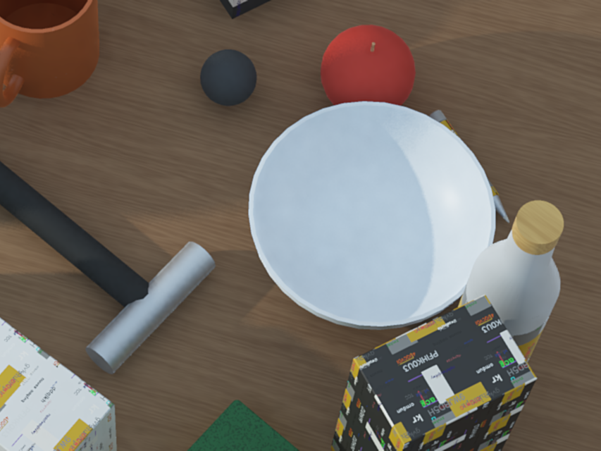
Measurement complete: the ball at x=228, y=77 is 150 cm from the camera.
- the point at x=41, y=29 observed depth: 144 cm
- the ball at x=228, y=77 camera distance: 150 cm
